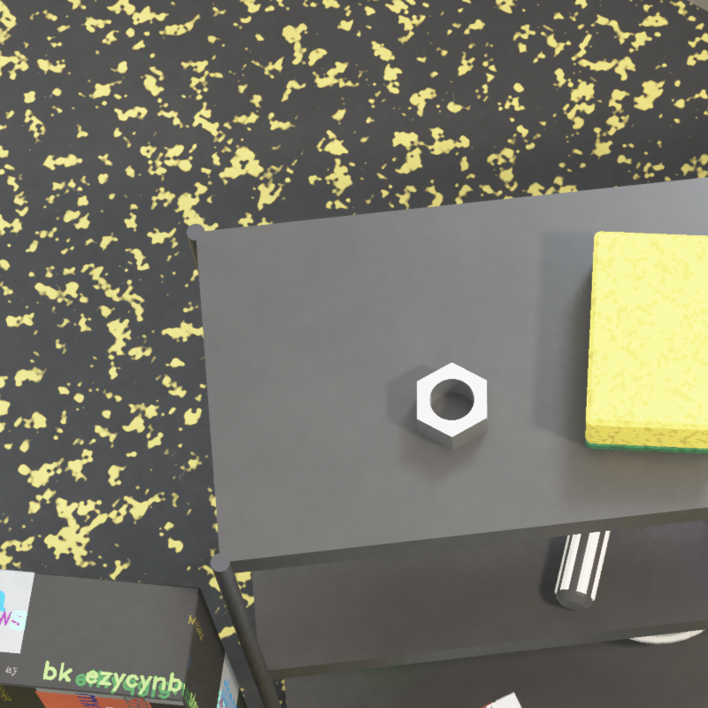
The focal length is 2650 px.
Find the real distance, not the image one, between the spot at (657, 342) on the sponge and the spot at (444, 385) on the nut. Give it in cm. approximately 10 centimetres
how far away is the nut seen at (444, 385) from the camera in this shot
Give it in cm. approximately 123 centimetres
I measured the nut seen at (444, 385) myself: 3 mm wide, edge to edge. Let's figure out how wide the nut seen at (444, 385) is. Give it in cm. That 3 mm doesn't fit this picture. I'd estimate 3 centimetres.
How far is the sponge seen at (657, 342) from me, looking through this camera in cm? approximately 122 centimetres
